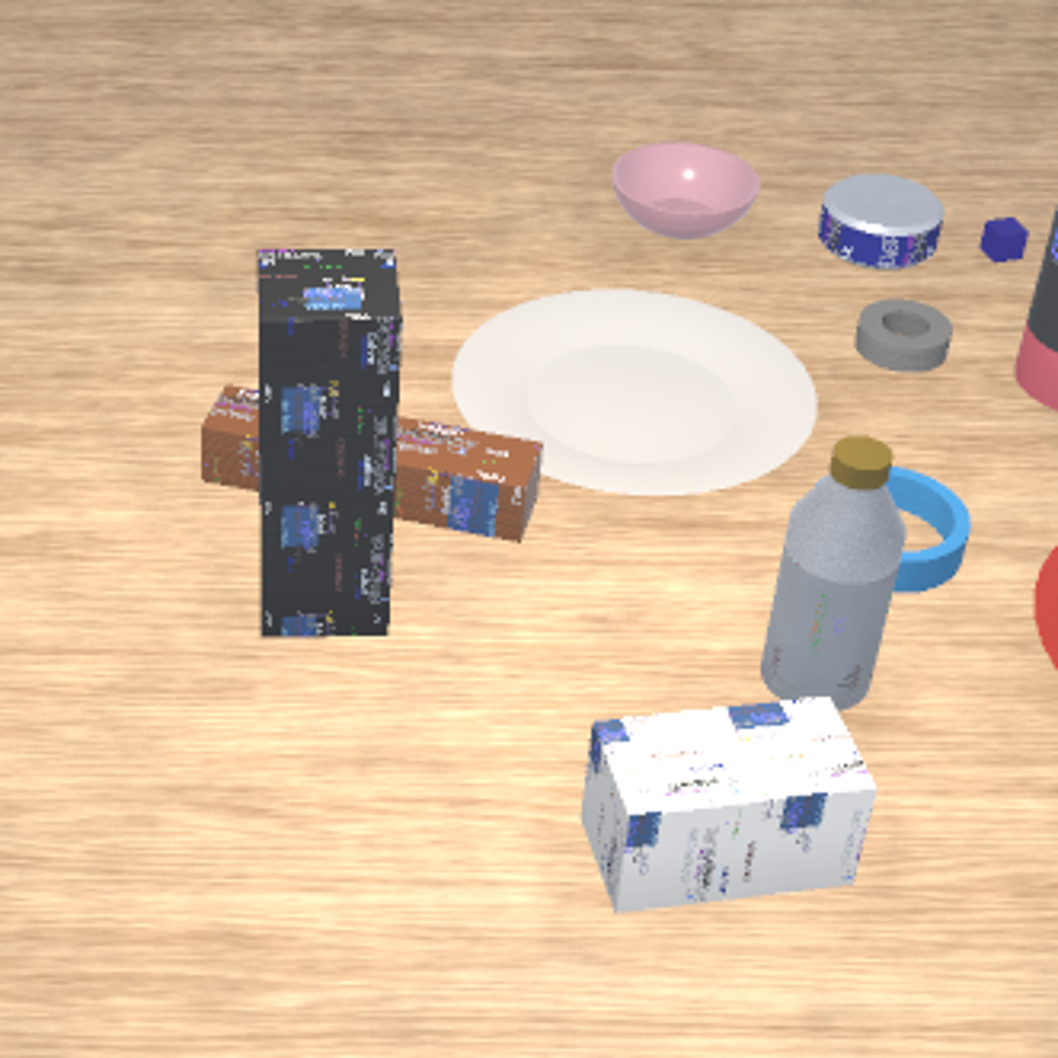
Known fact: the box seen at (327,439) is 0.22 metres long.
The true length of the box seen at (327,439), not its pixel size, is 0.22 metres.
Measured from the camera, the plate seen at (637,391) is 1.39 metres away.
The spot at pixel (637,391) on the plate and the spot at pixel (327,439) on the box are 0.34 metres apart.
